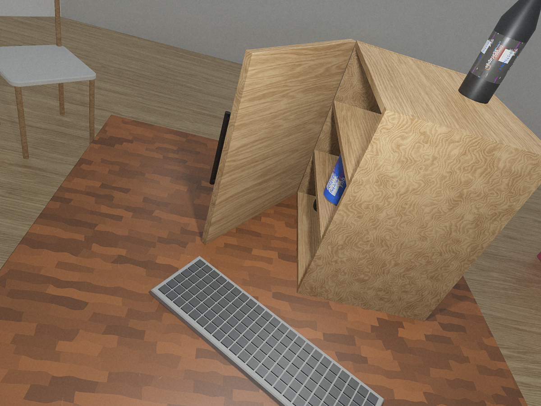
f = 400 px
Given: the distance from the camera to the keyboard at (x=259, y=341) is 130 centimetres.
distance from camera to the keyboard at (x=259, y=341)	130 centimetres.
